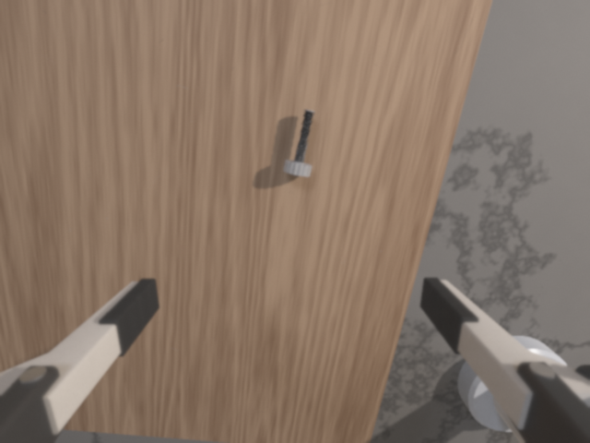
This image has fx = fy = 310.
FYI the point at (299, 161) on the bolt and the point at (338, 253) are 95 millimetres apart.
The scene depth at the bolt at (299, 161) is 247 millimetres.
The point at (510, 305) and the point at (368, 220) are 175 millimetres apart.
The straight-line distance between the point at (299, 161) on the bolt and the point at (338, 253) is 95 millimetres.
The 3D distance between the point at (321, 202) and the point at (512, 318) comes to 233 millimetres.
